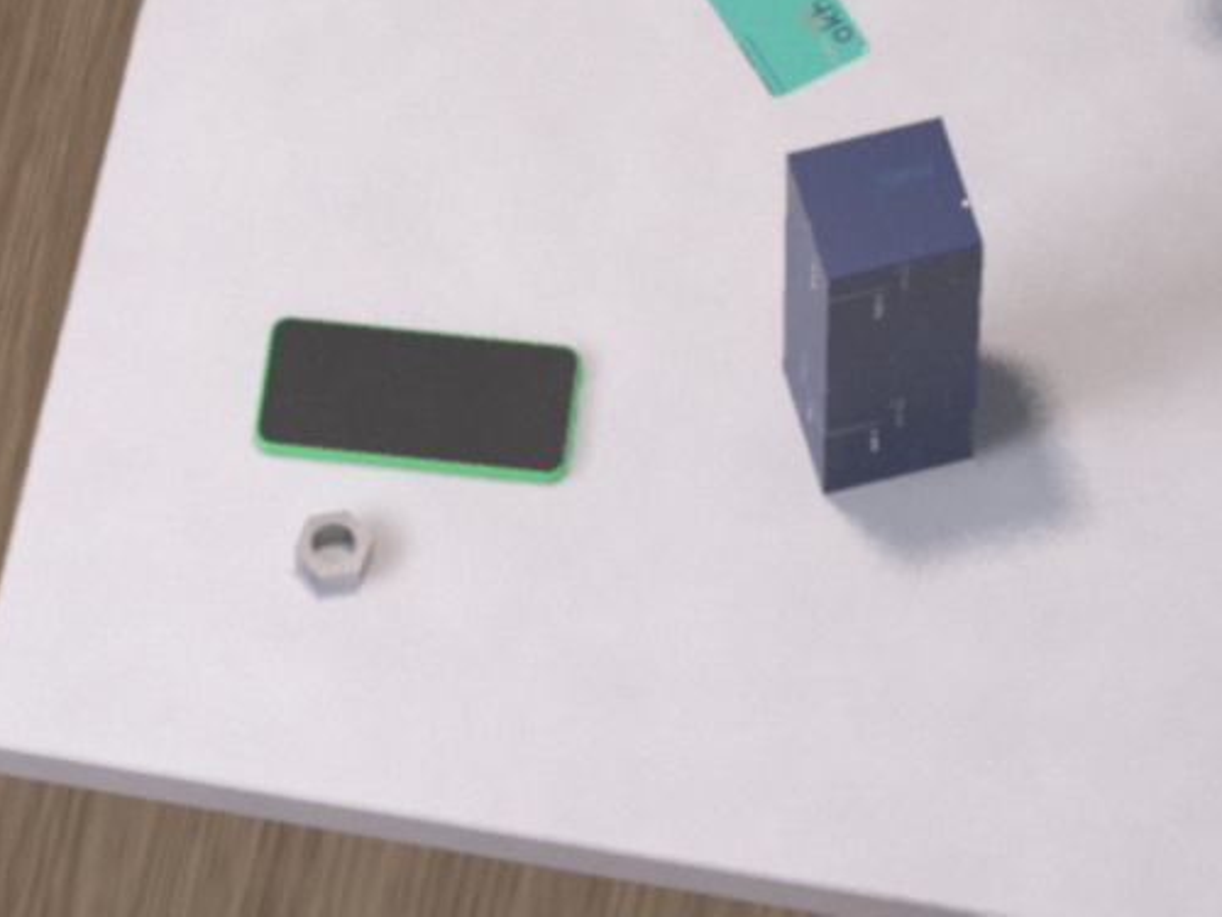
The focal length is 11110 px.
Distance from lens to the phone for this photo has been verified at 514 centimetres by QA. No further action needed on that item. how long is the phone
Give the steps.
Distance ≈ 514.0 cm (from the question)
Edge pixels: (263, 383), (574, 415)
Size in pixels = √((574 - 263)² + (415 - 383)²) = 313 px
Physical size = distance × size in pixels / focal length = 514.0 × 313 / 11110 = 14.5 cm
